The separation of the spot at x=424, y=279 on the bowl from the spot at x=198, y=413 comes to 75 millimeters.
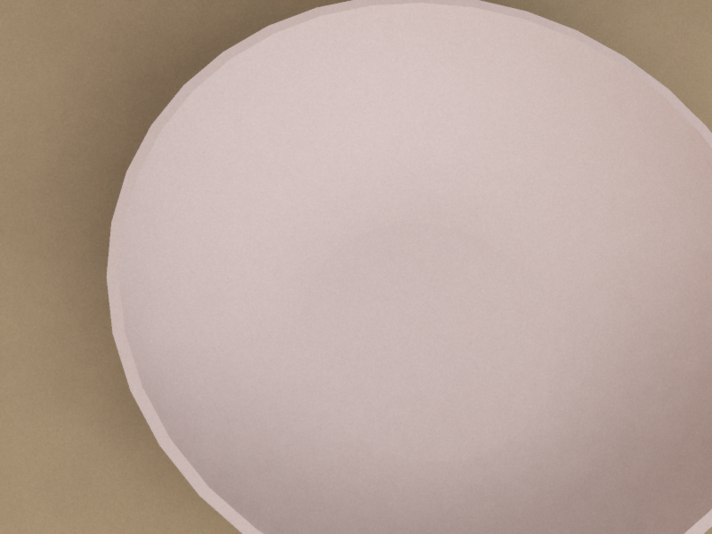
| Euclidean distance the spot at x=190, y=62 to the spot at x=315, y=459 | 120 millimeters |
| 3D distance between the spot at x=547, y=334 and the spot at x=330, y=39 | 93 millimeters |
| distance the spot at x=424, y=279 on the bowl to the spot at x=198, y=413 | 75 millimeters |
